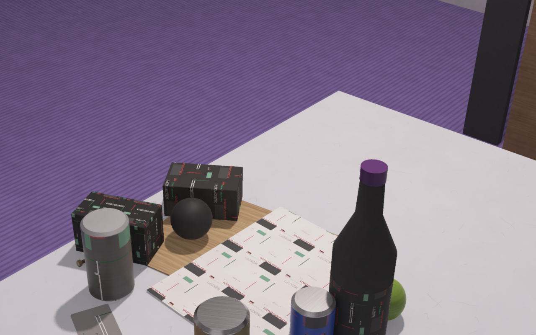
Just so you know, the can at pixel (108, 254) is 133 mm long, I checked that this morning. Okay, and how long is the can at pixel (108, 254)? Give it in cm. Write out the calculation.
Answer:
Actual span = 13.3 cm (from the question)
Answer: 13.3 cm
